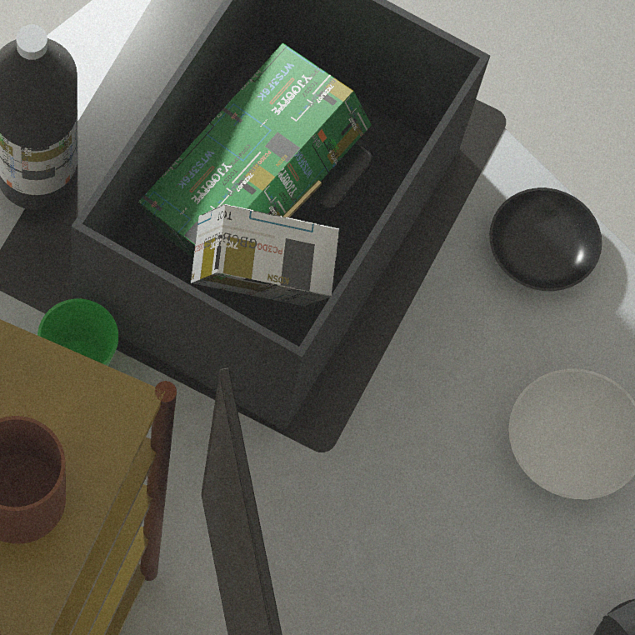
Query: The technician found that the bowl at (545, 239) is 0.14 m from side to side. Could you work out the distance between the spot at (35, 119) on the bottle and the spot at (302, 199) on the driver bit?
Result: 0.34 m
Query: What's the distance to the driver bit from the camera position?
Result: 2.96 m.
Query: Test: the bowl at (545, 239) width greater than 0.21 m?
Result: no
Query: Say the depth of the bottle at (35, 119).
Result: It's 2.9 m away.
